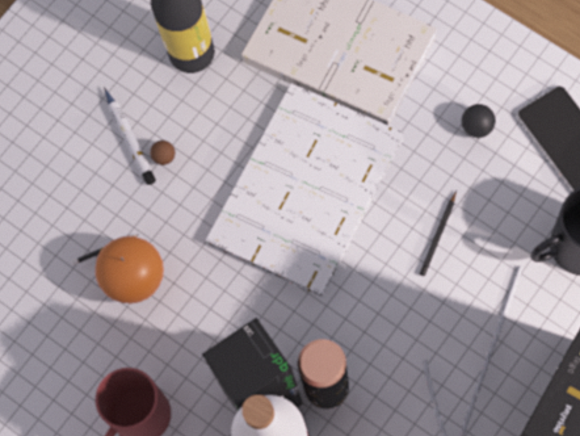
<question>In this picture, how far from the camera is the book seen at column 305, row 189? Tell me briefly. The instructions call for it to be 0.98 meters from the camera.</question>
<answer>Close to 1.61 meters.</answer>
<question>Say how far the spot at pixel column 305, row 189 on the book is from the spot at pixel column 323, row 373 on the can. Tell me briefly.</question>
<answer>About 0.28 meters.</answer>
